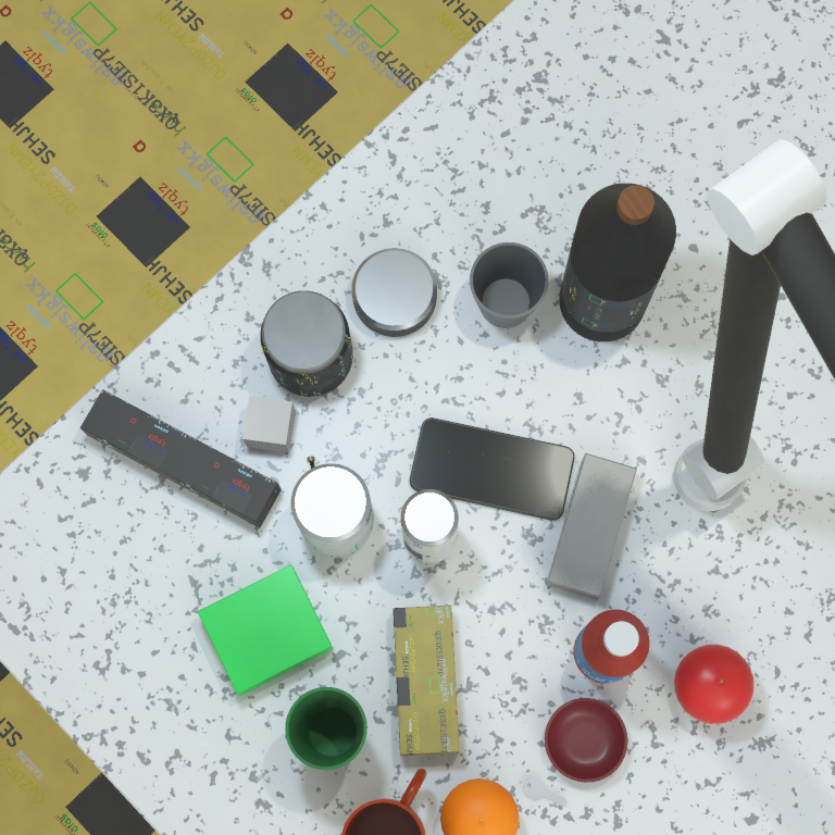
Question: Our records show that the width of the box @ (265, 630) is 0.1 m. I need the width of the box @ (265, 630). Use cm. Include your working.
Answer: Physical size ≈ 10.0 cm (from the question)
There's nothing to calculate: the width is 10.0 cm.
